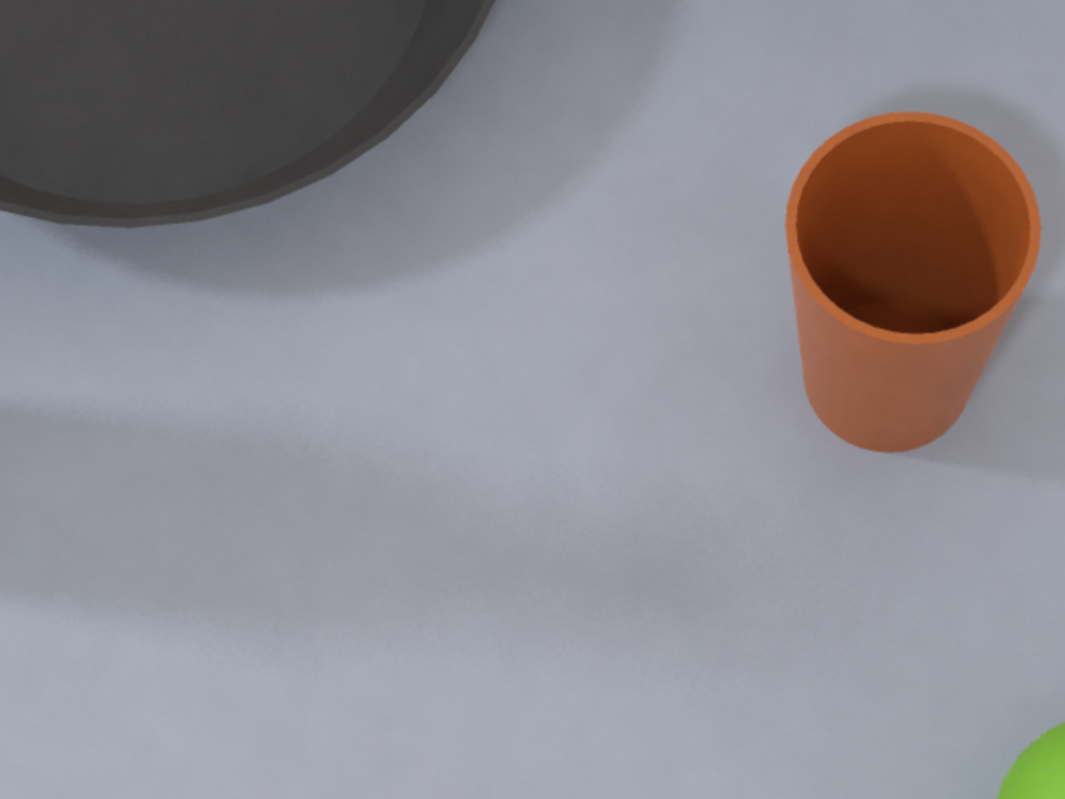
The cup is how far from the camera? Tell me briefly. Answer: Maybe 1.61m.
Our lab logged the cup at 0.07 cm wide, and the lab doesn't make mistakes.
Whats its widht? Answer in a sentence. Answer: It looks closer to 0.07m, so I'd double-check that 0.07 cm.
